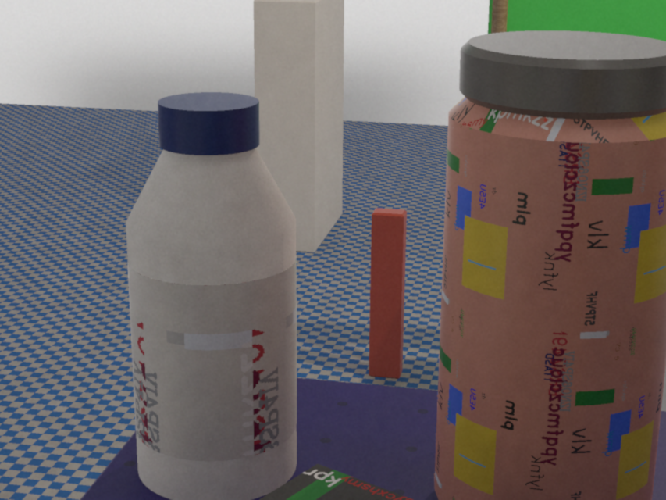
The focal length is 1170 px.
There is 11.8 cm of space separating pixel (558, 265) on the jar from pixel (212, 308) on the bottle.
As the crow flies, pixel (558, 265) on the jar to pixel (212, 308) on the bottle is 11.8 cm.
